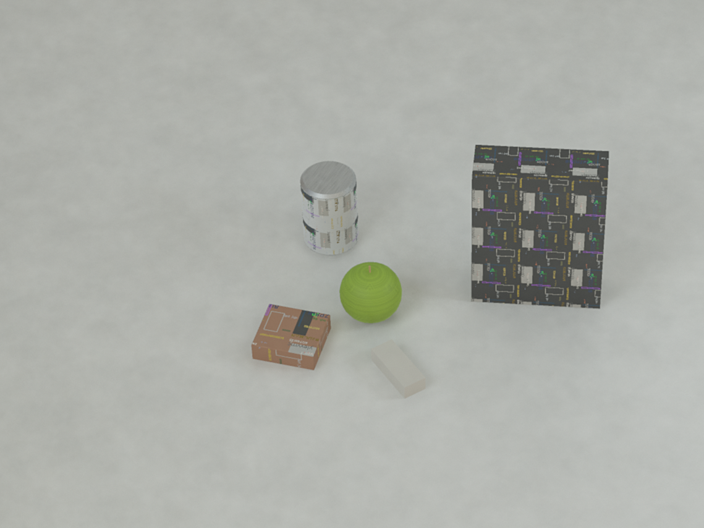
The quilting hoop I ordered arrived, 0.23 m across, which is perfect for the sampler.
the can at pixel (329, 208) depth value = 2.91 m
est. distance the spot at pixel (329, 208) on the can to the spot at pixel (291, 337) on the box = 0.19 m
